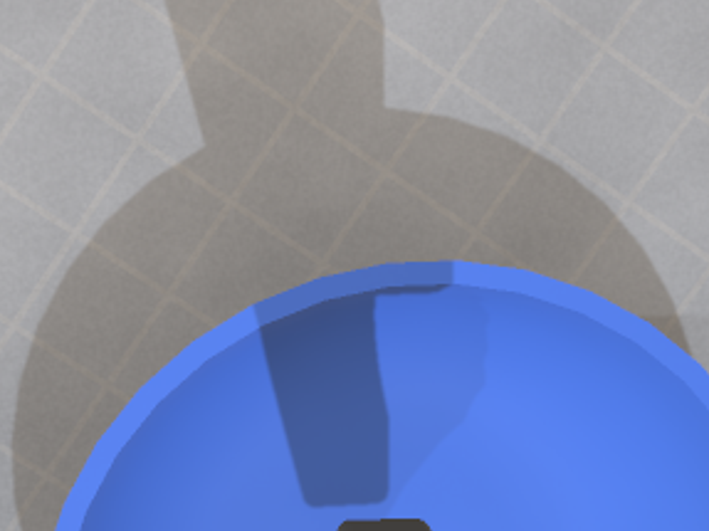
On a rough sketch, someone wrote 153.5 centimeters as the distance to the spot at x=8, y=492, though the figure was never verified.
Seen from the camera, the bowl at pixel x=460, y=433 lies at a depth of 15.9 centimeters.
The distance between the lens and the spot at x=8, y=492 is 15.1 centimeters.
